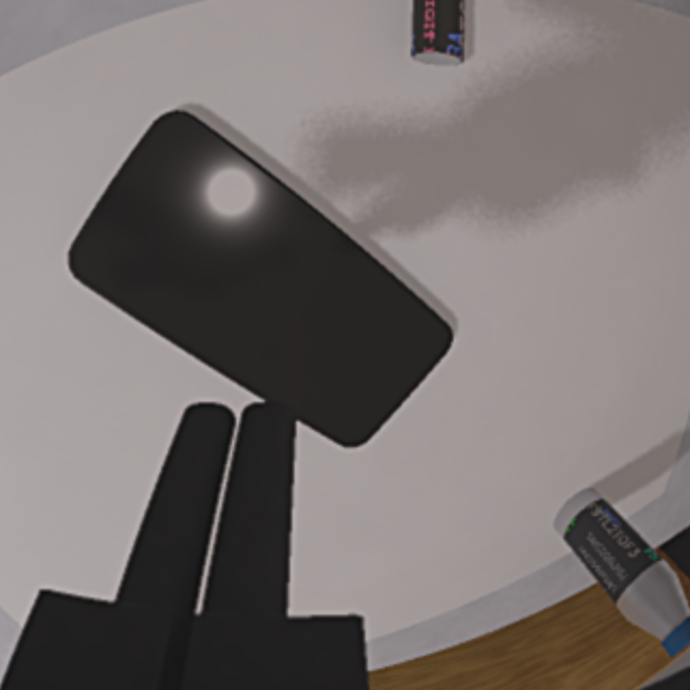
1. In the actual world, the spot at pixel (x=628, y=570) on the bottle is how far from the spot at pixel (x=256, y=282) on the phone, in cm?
28.8 cm
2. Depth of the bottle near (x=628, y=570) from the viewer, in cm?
22.5 cm
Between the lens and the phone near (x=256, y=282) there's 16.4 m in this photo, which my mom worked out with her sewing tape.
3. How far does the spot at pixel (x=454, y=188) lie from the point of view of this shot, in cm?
17.9 cm
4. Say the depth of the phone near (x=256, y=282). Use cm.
I think there's been a mix-up: it looks like 16.4 cm, not 16.4 m.
